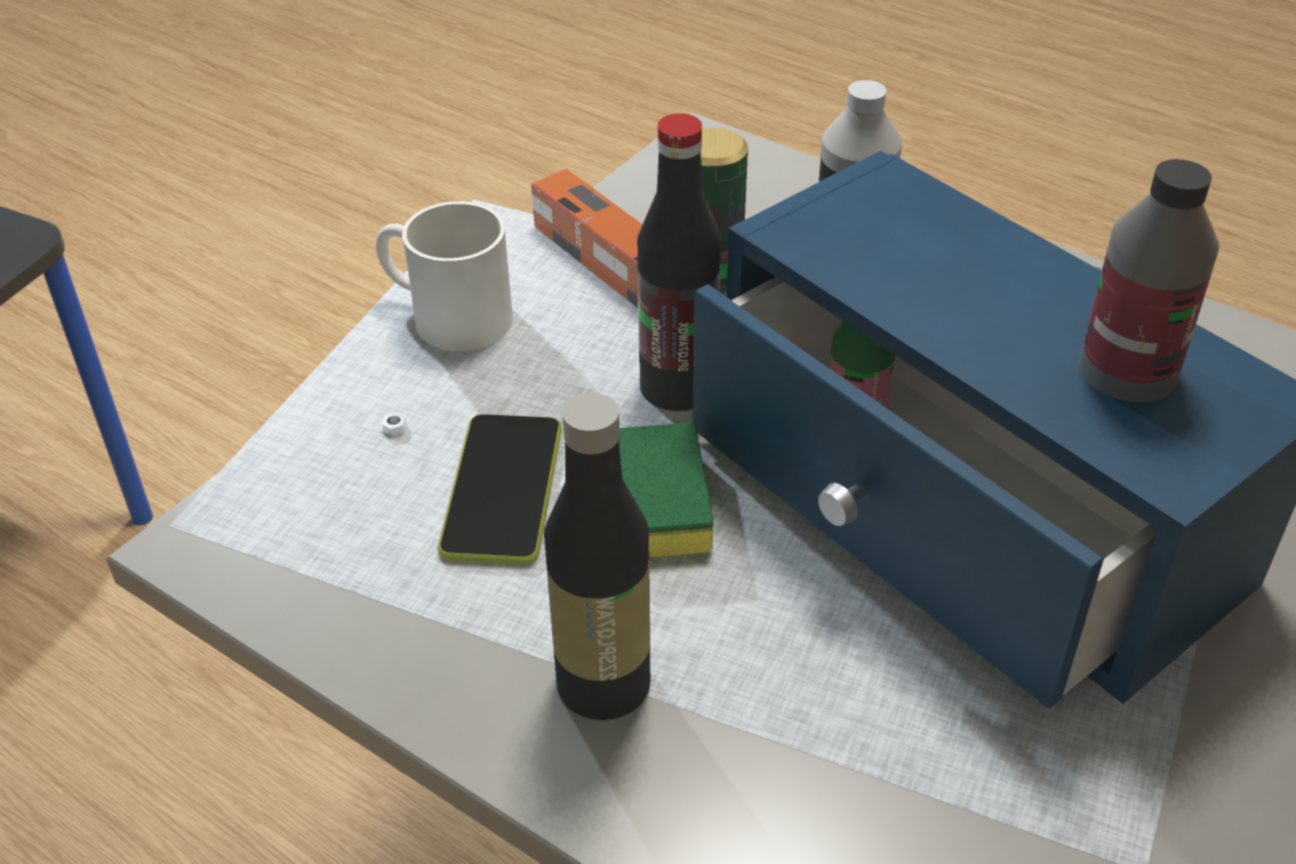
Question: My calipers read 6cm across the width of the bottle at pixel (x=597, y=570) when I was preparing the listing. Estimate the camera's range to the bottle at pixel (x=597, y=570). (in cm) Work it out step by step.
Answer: Physical size = 6.0 cm, as given
Edges: (545, 558), (649, 554)
Apparent size = sqrt((649 - 545)^2 + (558 - 554)^2) = 104 px
Focal length ≈ 1470 px
Depth = focal length * physical size / apparent size = 1470 * 6.0 / 104 = 84.8 cm
